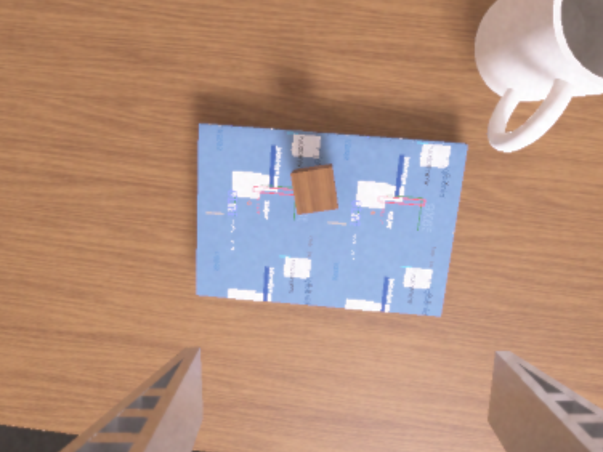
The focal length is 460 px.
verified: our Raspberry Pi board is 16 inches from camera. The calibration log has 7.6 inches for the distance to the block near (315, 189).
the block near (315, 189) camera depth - 7.6 inches.
